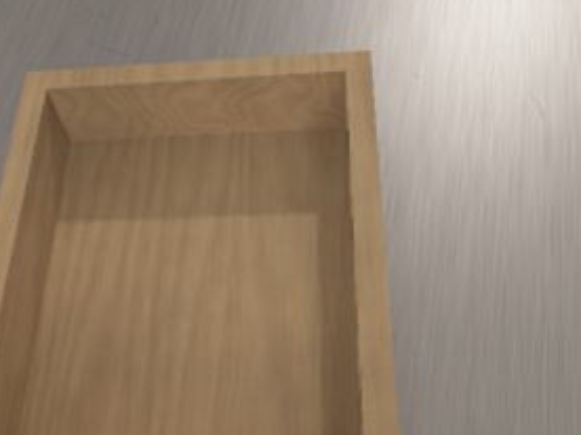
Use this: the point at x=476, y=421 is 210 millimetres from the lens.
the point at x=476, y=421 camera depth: 210 millimetres
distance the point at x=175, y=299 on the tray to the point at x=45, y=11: 141 millimetres
